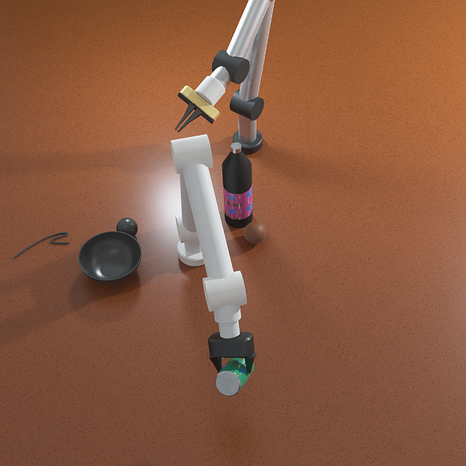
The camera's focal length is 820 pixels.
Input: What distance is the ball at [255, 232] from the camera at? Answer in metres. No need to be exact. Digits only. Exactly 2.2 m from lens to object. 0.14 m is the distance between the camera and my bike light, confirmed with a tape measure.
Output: 2.2
